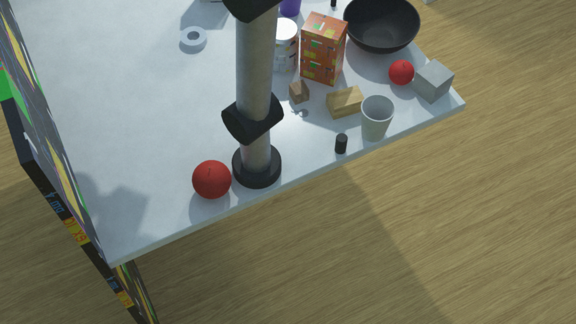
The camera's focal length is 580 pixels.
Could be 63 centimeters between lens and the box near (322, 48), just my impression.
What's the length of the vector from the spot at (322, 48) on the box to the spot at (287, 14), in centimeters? 26.1 centimeters
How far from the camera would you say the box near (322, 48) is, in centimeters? 131.9 centimeters
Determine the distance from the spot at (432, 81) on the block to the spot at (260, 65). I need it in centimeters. 55.7 centimeters
